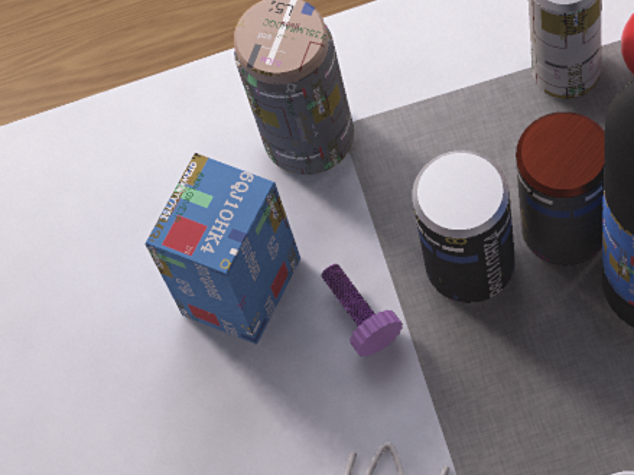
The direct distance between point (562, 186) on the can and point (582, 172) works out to 0.02 m.
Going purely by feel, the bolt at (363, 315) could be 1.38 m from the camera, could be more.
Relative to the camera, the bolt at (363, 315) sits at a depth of 1.33 m.
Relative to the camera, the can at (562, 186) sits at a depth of 1.25 m.
